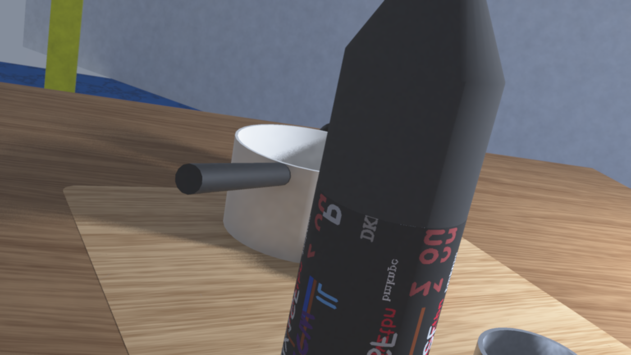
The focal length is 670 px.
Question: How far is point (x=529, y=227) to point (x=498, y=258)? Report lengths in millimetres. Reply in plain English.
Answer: The direct distance between point (x=529, y=227) and point (x=498, y=258) works out to 158 millimetres.

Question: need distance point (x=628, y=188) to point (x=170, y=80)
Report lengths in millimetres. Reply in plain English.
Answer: From point (x=628, y=188) to point (x=170, y=80) it is 3723 millimetres.

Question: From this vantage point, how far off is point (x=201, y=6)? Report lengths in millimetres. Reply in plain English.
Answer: Along the camera's viewing axis, point (x=201, y=6) is 4322 millimetres out.

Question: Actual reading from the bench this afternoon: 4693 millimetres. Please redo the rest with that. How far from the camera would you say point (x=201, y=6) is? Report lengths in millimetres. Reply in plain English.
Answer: The z-distance from the camera to point (x=201, y=6) is 4693 millimetres.

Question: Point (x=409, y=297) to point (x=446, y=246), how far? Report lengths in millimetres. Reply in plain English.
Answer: Point (x=409, y=297) and point (x=446, y=246) are 37 millimetres apart.

